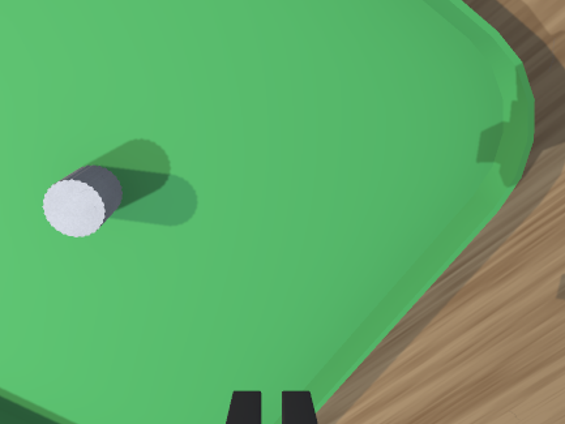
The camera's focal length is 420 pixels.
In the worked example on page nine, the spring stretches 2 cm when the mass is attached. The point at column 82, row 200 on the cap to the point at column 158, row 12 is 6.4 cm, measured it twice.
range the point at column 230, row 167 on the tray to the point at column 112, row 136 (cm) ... 4.2
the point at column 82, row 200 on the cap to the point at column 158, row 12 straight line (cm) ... 6.4
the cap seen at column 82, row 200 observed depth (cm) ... 13
